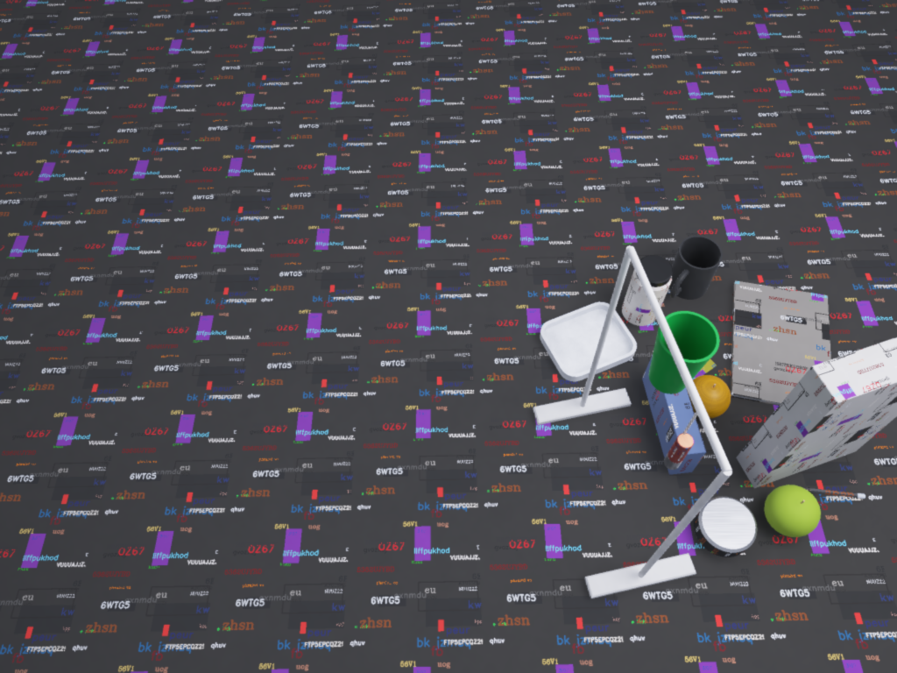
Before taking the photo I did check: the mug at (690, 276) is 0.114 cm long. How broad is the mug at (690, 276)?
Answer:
0.069 m.
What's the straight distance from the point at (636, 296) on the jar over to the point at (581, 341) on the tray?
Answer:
0.124 m.
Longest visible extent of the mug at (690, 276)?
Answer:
0.114 cm can't be right. It looks like about 0.114 m.
